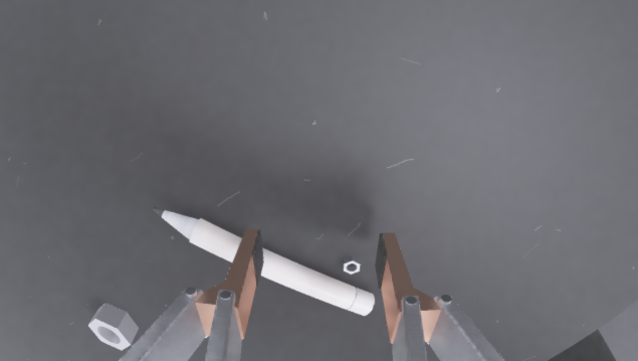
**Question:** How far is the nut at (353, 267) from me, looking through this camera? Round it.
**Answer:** 21 cm

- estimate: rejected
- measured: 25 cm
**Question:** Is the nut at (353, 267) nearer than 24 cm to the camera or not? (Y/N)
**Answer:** N

